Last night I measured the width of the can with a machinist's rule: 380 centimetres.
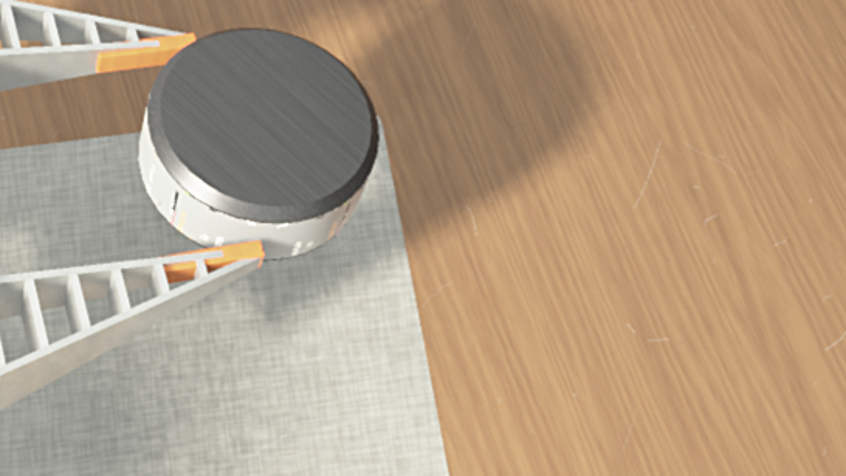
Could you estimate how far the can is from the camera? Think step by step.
380 centimetres can't be right, so I'll go by the picture.
Physical size ≈ 8.3 cm
Edges: (144, 119), (372, 166)
Size in pixels = √((372 − 144)² + (166 − 119)²) = 233 px
Focal length ≈ 1640 px
Depth = focal length × physical size / size in pixels = 1640 × 8.3 / 233 = 58.4 cm
